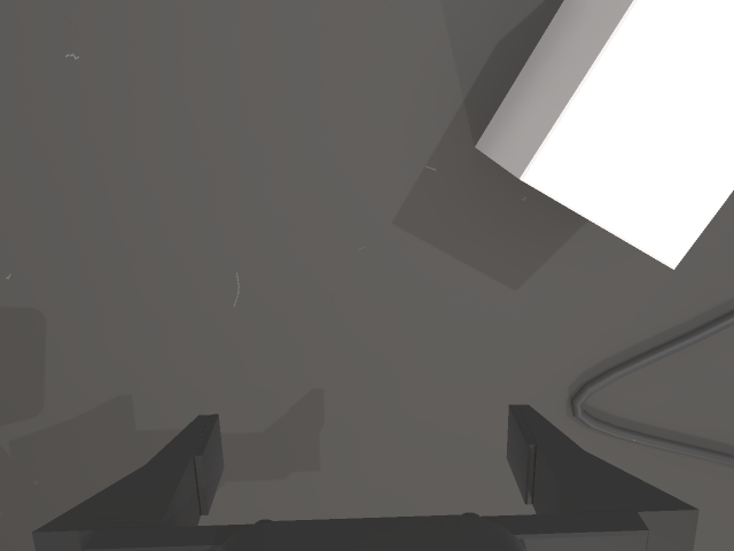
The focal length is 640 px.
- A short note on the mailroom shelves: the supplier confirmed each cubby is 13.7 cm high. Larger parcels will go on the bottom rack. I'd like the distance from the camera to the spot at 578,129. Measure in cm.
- Roughly 17.4 cm from the viewpoint.
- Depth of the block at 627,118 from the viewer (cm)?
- Estimated at 17.3 cm.
